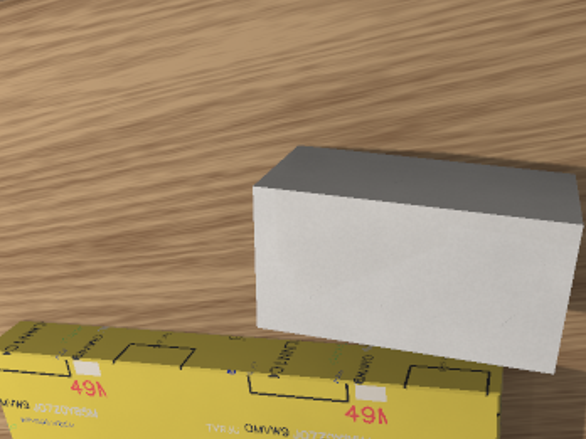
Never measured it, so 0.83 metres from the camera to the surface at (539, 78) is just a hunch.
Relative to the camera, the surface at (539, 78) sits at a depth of 0.184 metres.
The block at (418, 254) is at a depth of 0.172 metres.
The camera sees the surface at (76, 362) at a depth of 0.244 metres.
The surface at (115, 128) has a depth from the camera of 0.231 metres.
